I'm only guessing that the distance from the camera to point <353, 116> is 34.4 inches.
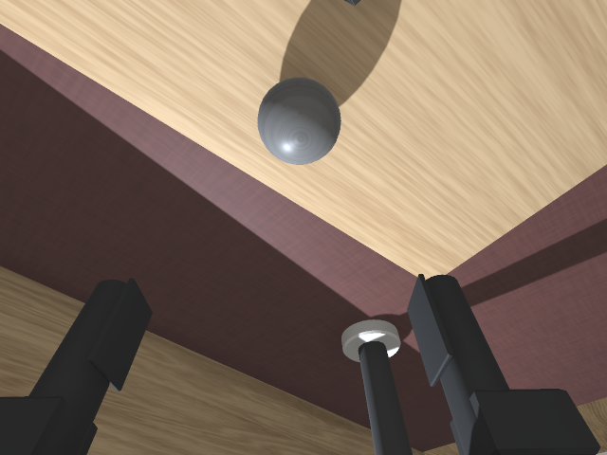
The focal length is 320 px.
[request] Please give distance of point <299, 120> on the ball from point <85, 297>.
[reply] 15.6 inches
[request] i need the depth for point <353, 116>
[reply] 11.4 inches
